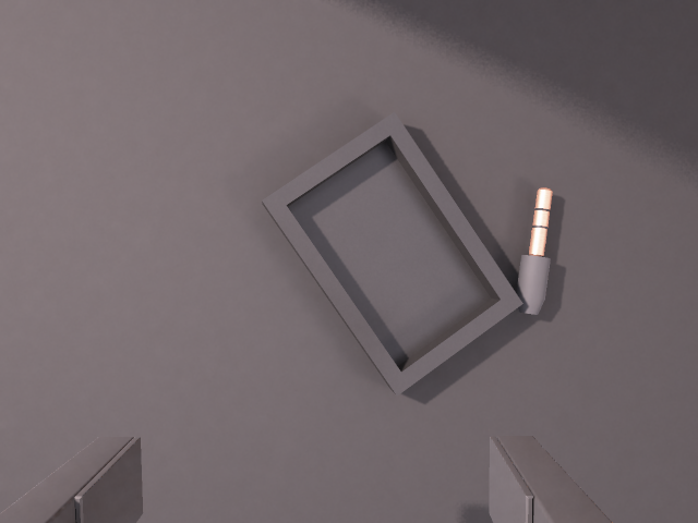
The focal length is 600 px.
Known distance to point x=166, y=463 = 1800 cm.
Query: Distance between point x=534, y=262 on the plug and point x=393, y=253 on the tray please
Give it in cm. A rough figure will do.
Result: 6 cm
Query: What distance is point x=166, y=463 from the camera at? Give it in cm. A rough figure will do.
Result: That 1800 cm doesn't fit this picture. I'd estimate 24 cm.
